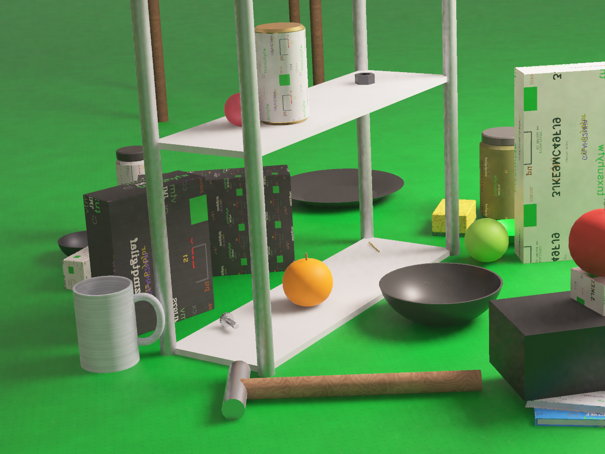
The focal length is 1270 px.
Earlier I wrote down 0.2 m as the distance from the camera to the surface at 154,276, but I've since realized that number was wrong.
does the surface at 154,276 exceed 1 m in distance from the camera yes
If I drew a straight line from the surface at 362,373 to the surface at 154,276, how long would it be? 0.3 m
